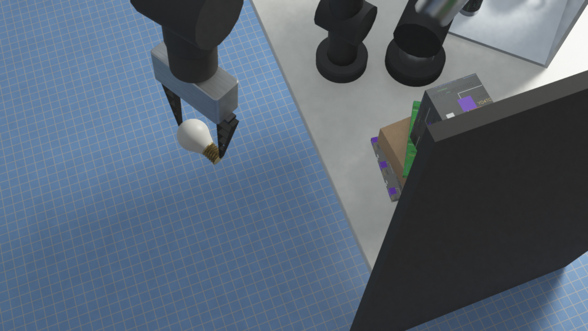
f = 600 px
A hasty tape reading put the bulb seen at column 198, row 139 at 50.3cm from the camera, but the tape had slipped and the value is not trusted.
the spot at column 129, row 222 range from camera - 210.3cm
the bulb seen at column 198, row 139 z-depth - 93cm
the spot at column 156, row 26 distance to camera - 247cm
